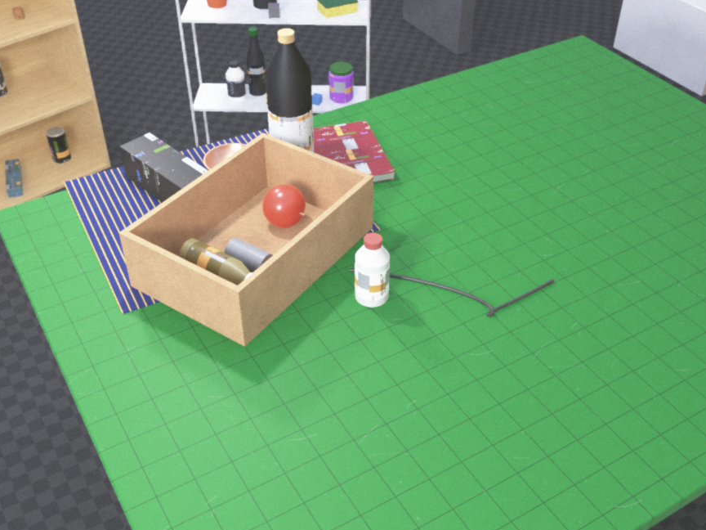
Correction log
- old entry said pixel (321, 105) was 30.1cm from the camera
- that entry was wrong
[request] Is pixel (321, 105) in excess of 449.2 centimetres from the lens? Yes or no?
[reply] No
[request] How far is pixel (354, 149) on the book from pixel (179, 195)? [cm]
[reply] 44.8 centimetres
